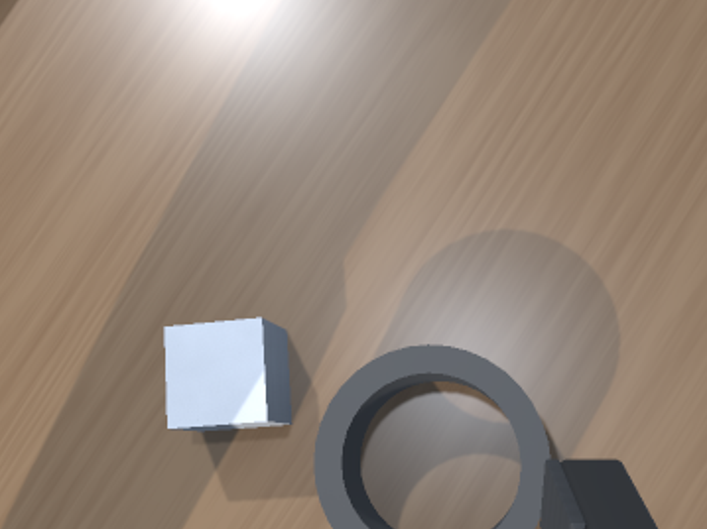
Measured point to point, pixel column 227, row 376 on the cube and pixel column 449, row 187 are 0.14m apart.
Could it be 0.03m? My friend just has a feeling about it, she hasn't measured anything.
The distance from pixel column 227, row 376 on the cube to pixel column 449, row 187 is 0.14m.
